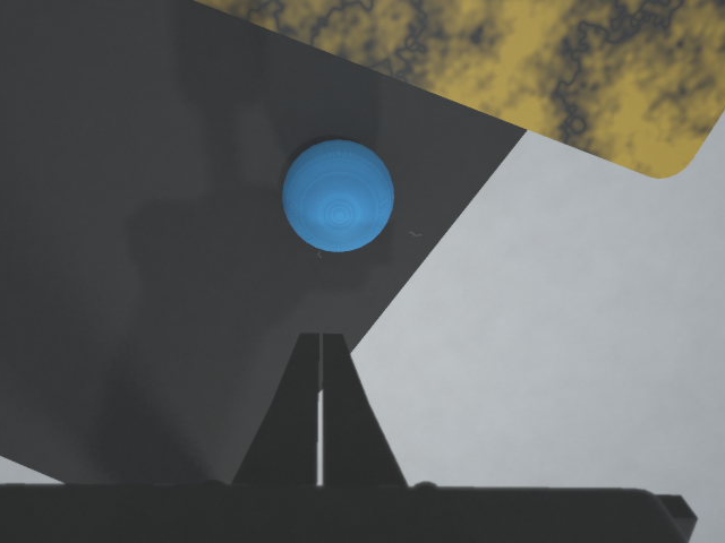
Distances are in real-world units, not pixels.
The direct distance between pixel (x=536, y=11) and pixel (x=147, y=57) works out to 195 mm.
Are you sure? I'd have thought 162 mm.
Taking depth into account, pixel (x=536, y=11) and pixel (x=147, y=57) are 195 mm apart.
